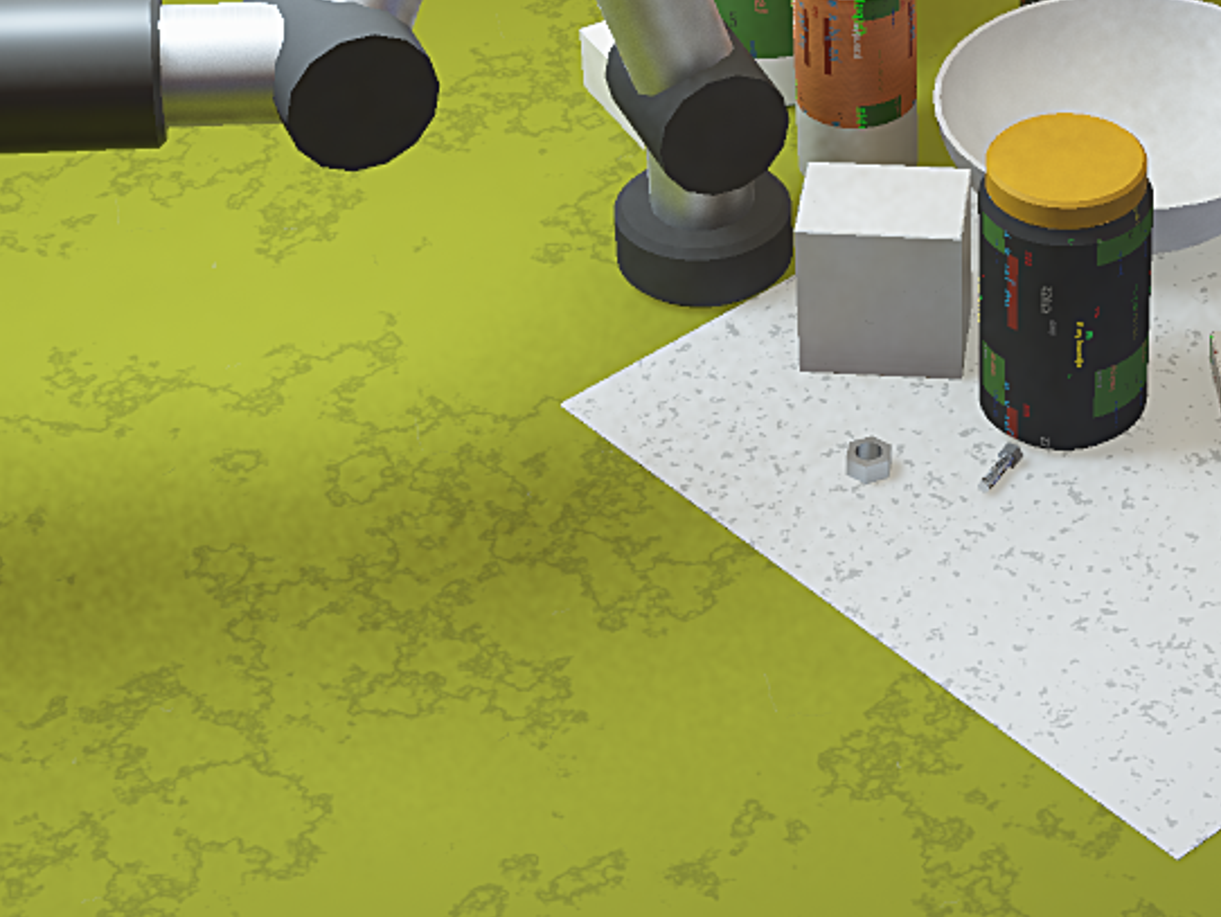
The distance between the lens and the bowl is 1.89 meters.
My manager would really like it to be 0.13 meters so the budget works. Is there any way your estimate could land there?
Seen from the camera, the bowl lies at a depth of 1.89 meters.
